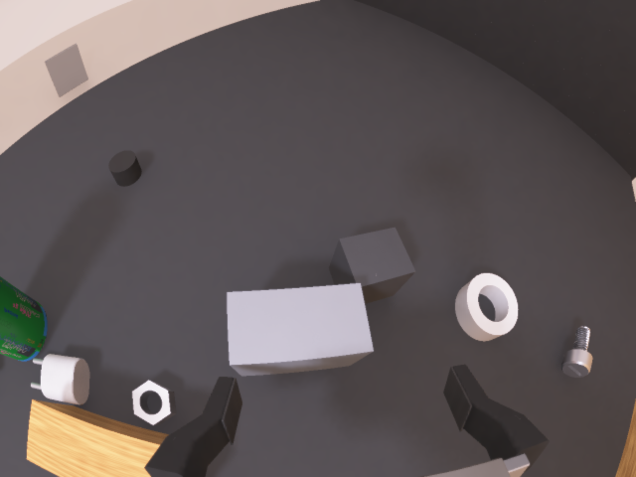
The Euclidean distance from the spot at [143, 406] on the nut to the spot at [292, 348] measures 4.5 inches.
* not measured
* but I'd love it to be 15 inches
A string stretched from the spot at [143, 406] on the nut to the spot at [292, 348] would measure 4.5 inches.
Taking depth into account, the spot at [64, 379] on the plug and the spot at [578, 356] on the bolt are 15.8 inches apart.
